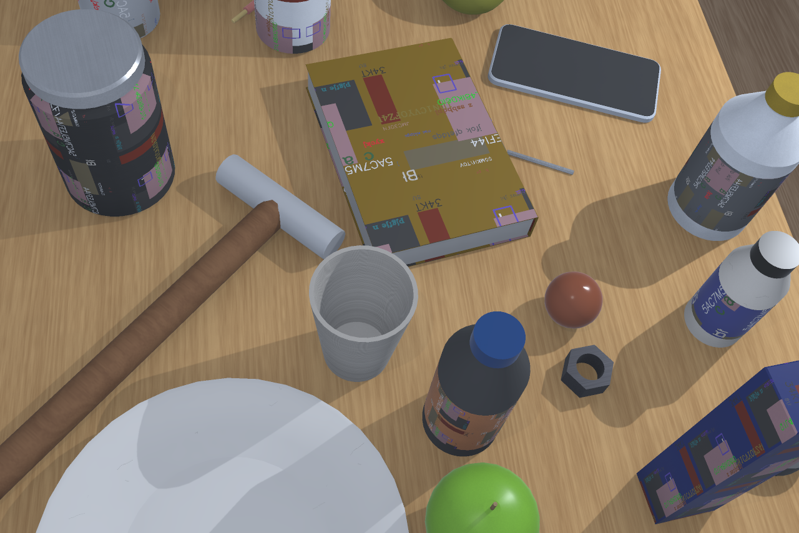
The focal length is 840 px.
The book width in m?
Around 0.136 metres
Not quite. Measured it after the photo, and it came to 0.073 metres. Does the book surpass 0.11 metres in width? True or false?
False
